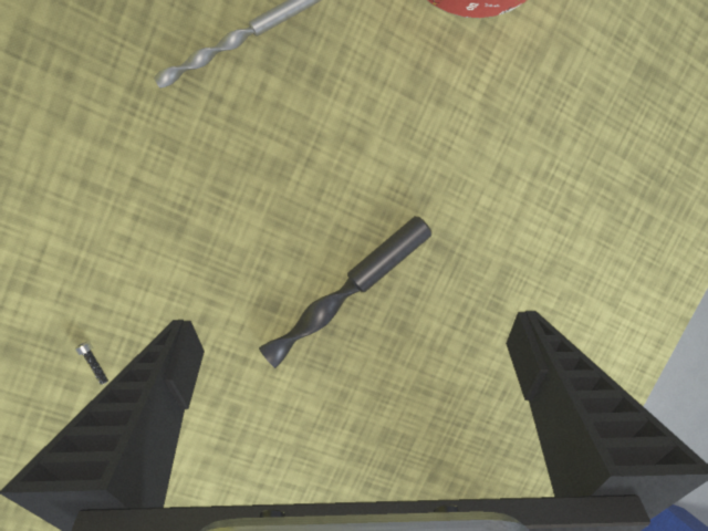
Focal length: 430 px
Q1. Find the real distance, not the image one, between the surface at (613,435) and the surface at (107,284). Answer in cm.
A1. They're about 19.2cm apart.

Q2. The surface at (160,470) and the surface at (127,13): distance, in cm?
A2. Somewhere around 16.9cm.

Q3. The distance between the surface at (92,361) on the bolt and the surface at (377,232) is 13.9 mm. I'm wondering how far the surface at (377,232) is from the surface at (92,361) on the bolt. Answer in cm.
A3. Roughly 13.9cm. The 13.9 mm figure must have the wrong number or unit.

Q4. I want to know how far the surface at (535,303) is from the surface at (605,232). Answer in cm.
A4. Around 5.2cm.

